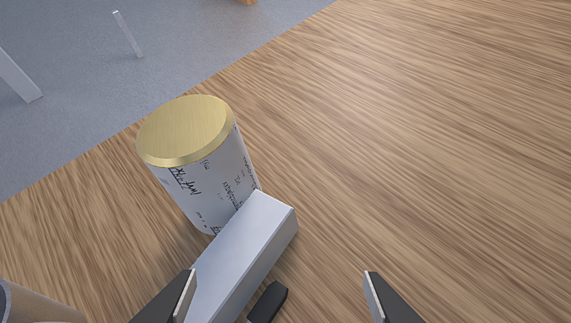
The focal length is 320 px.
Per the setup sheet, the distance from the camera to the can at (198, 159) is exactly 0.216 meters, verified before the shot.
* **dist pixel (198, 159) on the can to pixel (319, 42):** 0.33 meters
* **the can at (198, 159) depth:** 0.216 meters
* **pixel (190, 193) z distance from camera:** 0.24 meters
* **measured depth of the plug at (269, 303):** 0.246 meters
